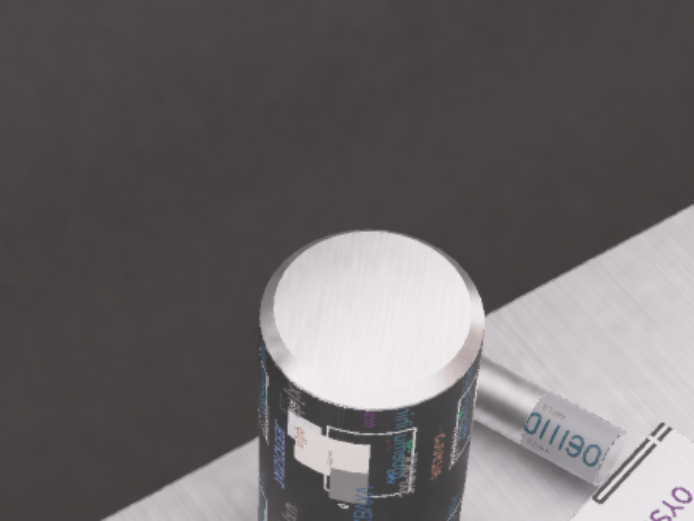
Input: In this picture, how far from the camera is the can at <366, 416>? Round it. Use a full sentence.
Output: The distance between the lens and the can at <366, 416> is 72 cm.
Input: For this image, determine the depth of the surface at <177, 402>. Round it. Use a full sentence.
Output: The distance between the lens and the surface at <177, 402> is 105 cm.
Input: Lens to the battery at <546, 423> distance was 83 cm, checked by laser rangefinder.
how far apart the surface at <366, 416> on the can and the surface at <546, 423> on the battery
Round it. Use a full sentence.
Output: Going straight from the surface at <366, 416> on the can to the surface at <546, 423> on the battery covers 13 cm.
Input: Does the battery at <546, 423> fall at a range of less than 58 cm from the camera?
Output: No
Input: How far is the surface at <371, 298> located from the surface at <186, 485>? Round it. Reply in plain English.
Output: Straight-line distance, the surface at <371, 298> to the surface at <186, 485>: 14 cm.
